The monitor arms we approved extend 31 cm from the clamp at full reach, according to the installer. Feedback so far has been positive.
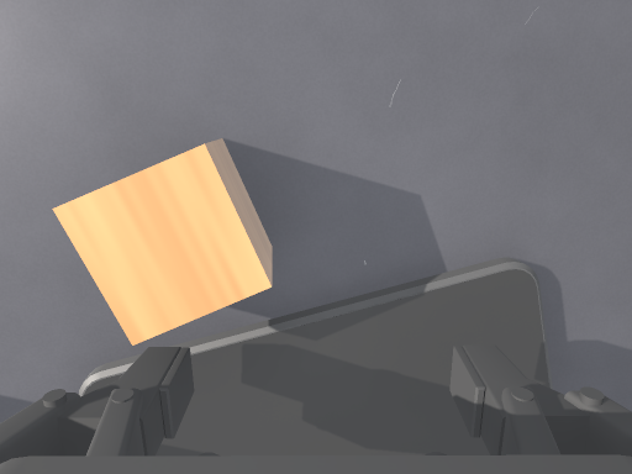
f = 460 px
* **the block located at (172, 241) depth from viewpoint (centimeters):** 10.6
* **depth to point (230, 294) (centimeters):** 11
